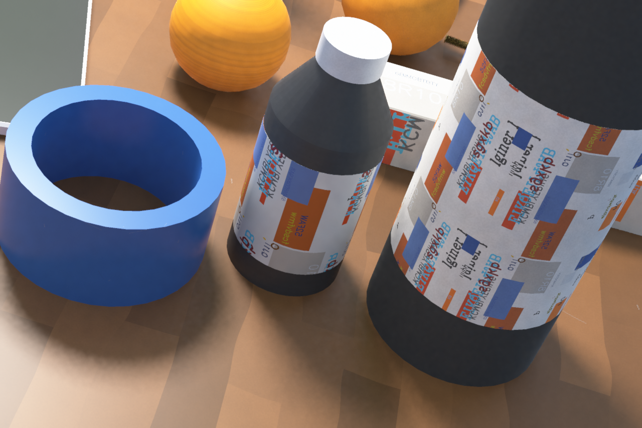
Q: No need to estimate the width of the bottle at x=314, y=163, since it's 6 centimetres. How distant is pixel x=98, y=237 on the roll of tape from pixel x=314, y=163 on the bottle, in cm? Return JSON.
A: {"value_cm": 10}
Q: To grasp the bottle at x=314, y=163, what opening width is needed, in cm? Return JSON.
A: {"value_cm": 6}
